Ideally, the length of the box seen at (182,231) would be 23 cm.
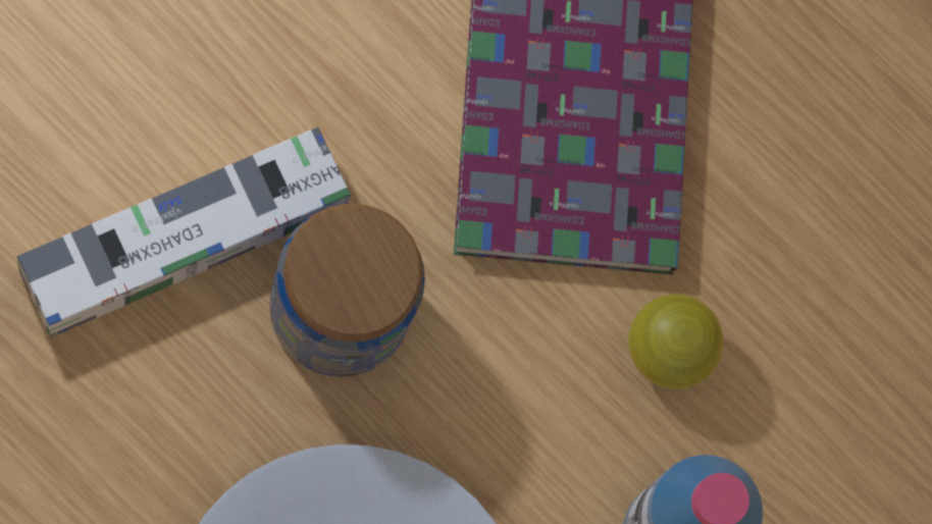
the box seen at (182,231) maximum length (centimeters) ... 19
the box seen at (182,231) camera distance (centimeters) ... 182
